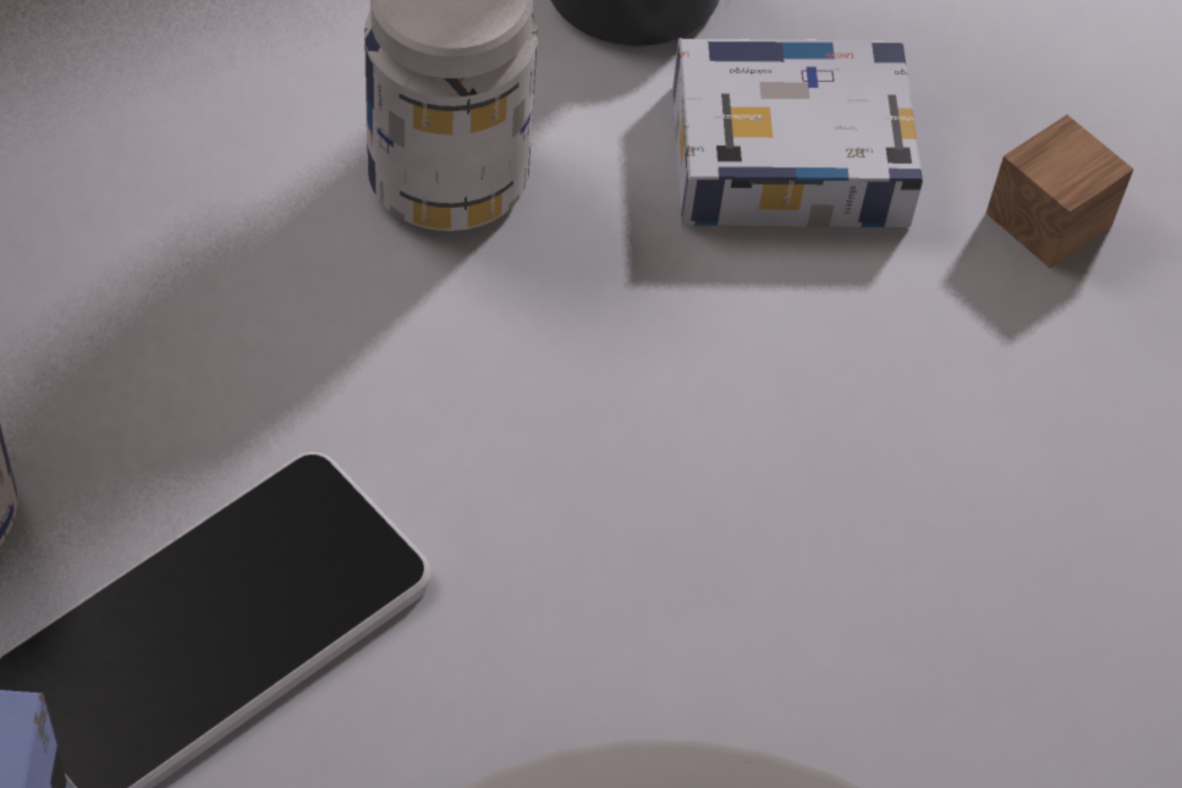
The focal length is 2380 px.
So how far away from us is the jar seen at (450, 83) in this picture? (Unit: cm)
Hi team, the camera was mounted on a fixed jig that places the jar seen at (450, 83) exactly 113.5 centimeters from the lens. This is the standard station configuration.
113.5

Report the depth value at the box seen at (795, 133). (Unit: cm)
121.6

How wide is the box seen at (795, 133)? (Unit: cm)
12.1

